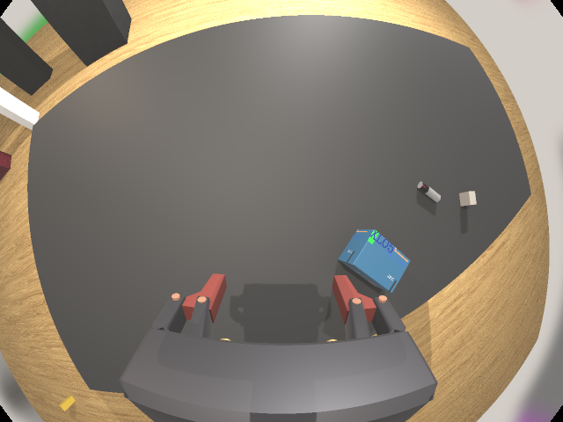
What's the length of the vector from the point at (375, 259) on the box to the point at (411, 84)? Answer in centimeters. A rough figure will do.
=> 37
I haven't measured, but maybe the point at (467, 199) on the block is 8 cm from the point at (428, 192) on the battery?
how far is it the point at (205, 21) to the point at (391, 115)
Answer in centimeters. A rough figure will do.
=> 169
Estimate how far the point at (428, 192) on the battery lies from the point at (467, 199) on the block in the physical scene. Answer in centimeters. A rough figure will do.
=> 11
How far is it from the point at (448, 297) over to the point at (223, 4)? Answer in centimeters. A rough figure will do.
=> 290
